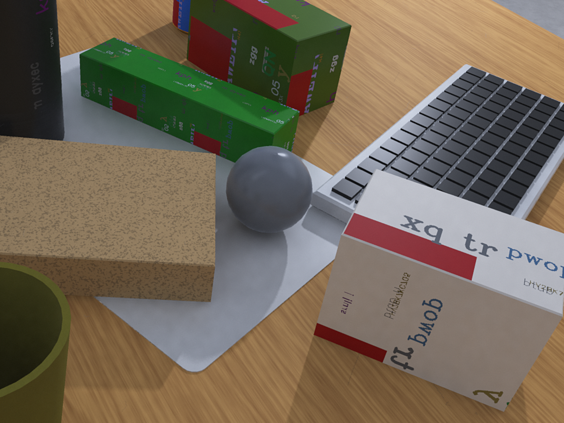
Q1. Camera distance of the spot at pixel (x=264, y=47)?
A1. About 53.7 cm.

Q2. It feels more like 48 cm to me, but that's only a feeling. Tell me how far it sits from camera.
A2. About 53.7 cm.

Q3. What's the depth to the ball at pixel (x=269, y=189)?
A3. About 40.4 cm.

